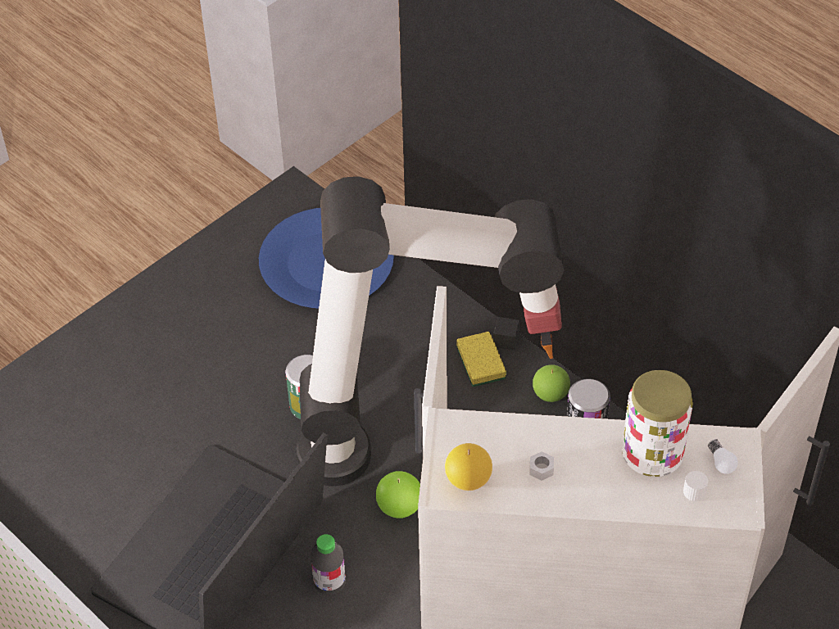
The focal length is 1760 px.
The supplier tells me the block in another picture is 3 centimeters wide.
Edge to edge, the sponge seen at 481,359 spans 7 centimeters.
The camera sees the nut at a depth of 241 centimeters.
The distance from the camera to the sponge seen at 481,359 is 329 centimeters.
